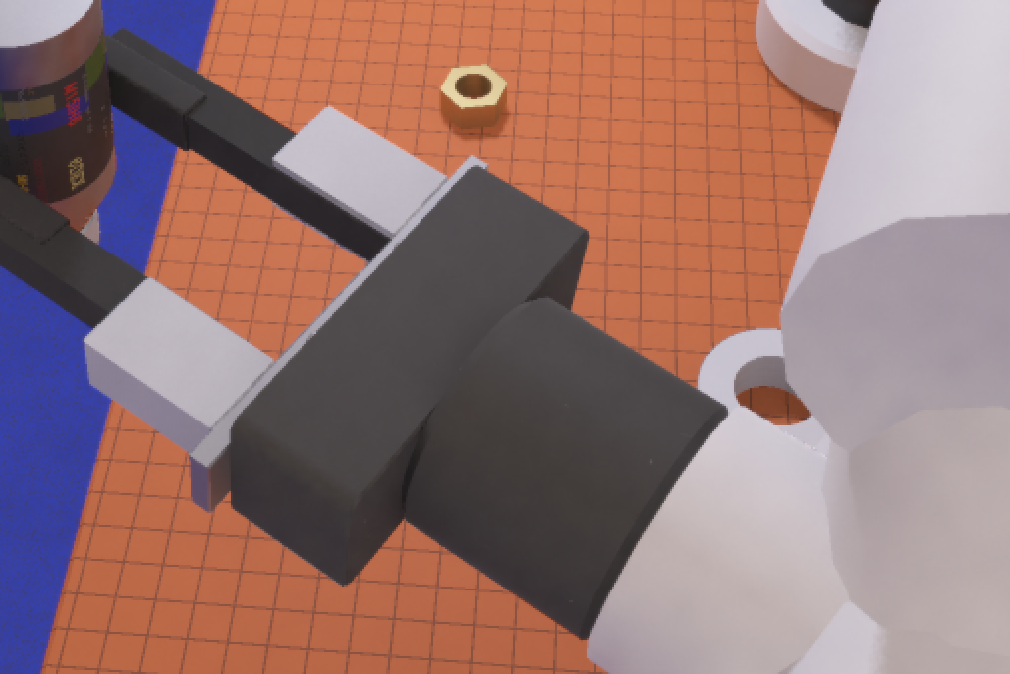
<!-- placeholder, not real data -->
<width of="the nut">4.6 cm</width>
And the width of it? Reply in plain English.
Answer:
In reality, the nut is 2.8 cm wide.
